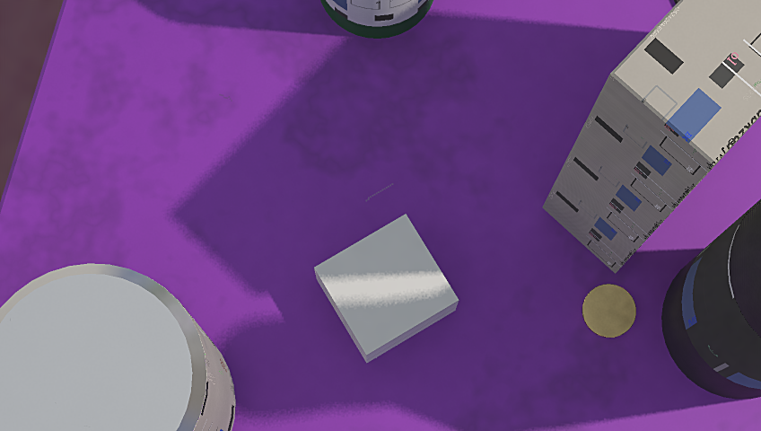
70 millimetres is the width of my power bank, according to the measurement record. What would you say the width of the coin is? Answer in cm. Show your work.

Depth: about 58.6 cm
Edges: (590, 292), (628, 330)
Apparent size = sqrt((628 - 590)^2 + (330 - 292)^2) = 54 px
Focal length: about 1500 px
True size = depth * apparent size / focal length = 58.6 * 54 / 1500 = 2.1 cm
